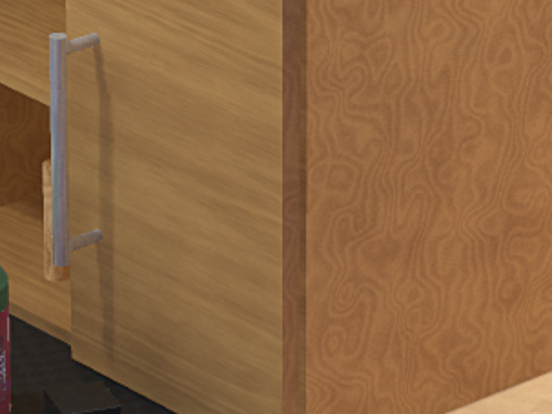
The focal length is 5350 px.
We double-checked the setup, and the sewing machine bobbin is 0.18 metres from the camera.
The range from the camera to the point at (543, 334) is 3.37 metres.
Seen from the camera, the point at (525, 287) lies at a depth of 3.34 metres.
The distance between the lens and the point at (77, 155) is 3.33 metres.
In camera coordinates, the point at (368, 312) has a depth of 3.25 metres.
